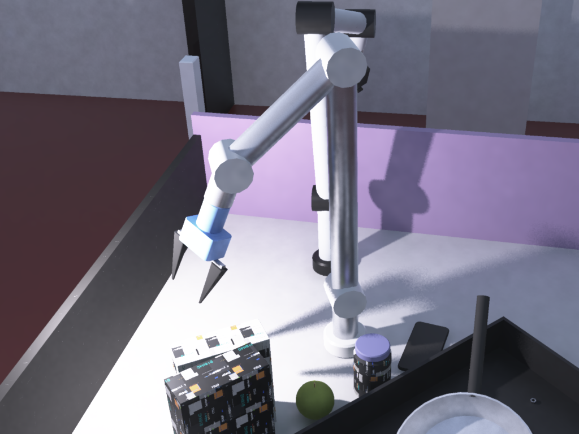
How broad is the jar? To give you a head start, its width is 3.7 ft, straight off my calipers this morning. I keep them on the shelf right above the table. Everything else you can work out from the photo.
It looks closer to 0.2 ft, so I'd double-check that 3.7 ft.

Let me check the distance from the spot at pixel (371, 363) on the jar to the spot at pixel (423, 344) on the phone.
0.7 ft

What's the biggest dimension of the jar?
0.3 ft

